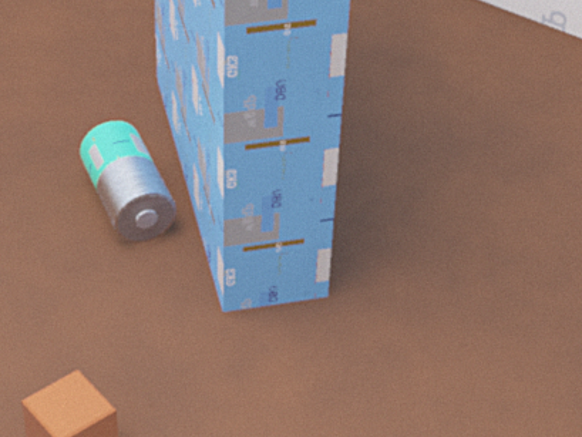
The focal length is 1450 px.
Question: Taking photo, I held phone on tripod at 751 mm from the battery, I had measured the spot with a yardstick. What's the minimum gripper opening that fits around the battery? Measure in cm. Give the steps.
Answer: Distance from the camera = 75.1 cm (your figure)
Edges: (100, 195), (156, 167)
Size in pixels = √((156 − 100)² + (195 − 167)²) = 63 px
Real size = distance from the camera × size in pixels ÷ focal length = 75.1 × 63 ÷ 1450 = 3.3 cm
